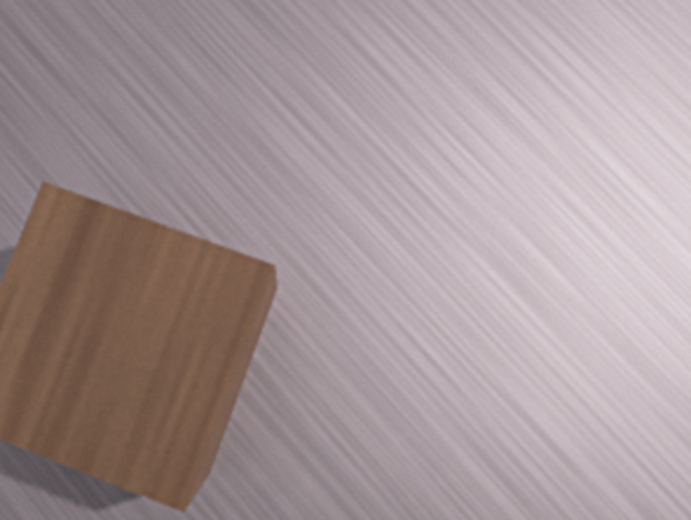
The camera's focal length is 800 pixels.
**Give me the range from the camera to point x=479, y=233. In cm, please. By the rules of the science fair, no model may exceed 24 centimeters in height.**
Approx. 16.9 centimeters.

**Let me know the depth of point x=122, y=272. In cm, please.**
Approx. 12.3 centimeters.

